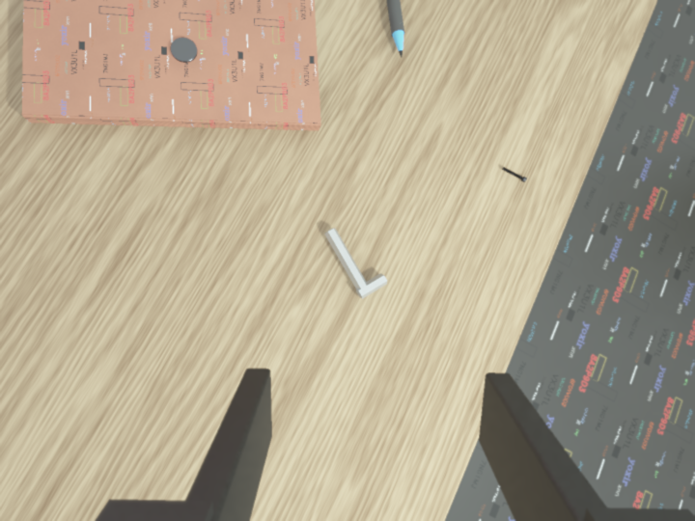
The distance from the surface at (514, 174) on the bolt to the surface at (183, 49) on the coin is 11 in.
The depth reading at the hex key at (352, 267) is 13 in.
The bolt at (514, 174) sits 15 in from the camera.
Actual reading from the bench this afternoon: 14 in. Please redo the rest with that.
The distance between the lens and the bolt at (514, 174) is 14 in.
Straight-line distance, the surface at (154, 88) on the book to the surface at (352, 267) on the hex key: 7 in.
